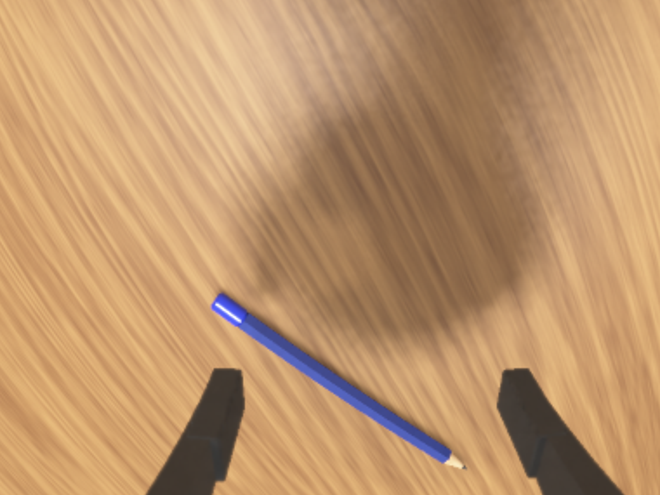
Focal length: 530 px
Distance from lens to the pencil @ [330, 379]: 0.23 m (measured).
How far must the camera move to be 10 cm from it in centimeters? 13 cm
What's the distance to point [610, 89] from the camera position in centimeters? 17.5 cm
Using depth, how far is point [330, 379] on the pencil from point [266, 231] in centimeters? 7.2 cm
